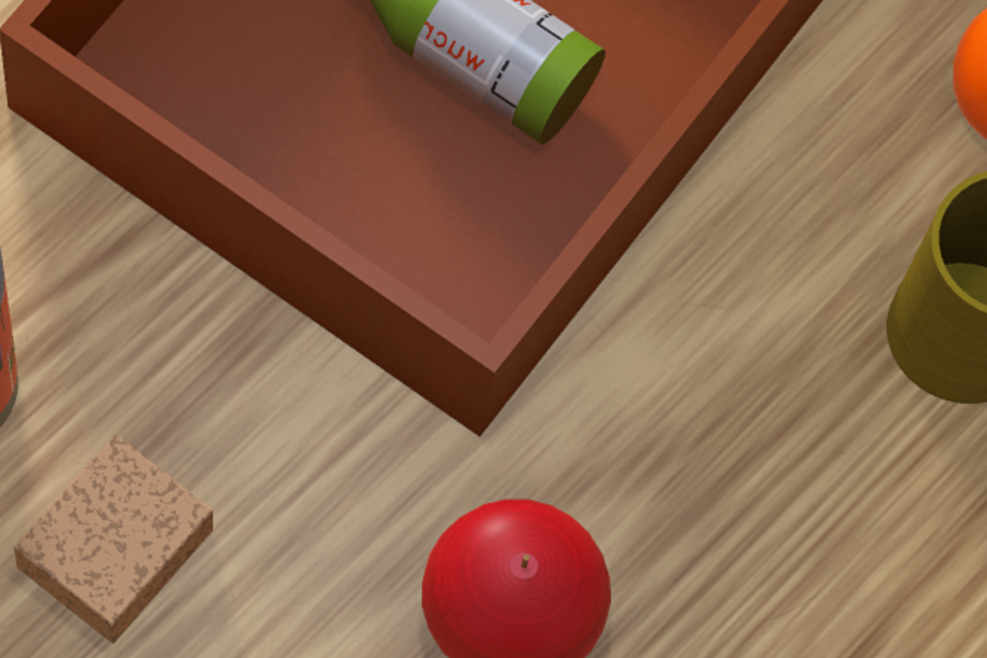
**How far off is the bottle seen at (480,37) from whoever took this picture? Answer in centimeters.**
145 centimetres

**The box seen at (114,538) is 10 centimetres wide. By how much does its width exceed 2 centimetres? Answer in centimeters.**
8 centimetres

